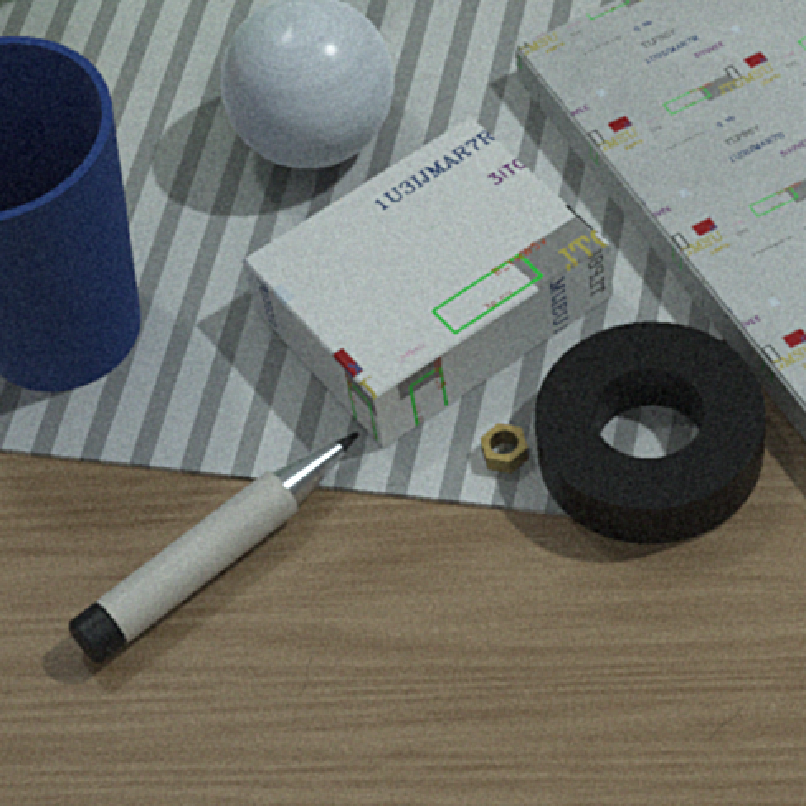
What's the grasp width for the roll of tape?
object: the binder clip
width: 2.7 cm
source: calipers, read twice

6.5 cm

